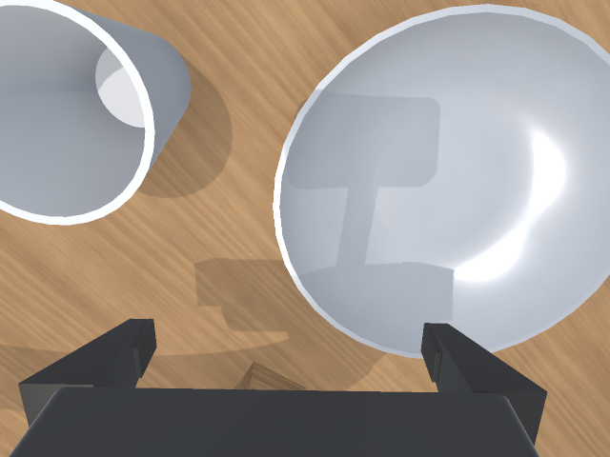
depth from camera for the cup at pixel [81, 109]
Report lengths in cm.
22.5cm.
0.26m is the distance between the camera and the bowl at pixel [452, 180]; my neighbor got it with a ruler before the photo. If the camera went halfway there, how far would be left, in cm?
13cm.
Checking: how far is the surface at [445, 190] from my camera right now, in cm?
26.2cm.
